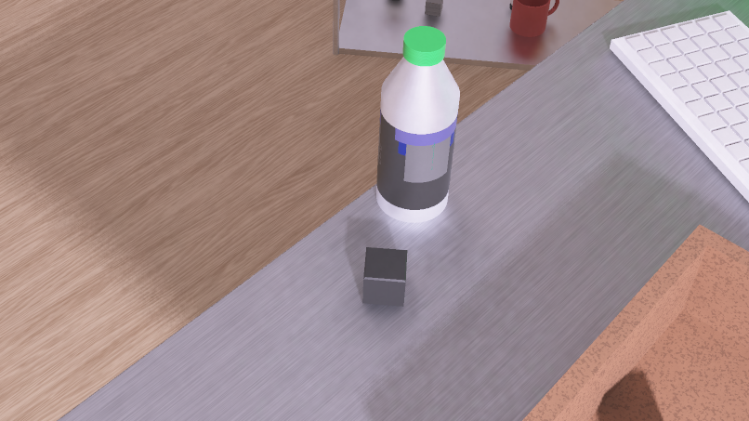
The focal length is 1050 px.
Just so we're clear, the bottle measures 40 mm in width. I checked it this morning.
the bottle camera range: 554 mm
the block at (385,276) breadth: 22 mm
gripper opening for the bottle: 40 mm
